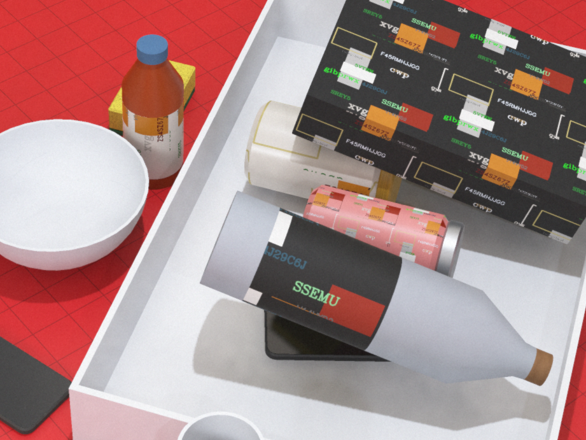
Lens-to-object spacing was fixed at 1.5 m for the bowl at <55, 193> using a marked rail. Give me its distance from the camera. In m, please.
1.5 m
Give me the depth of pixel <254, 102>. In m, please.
1.62 m
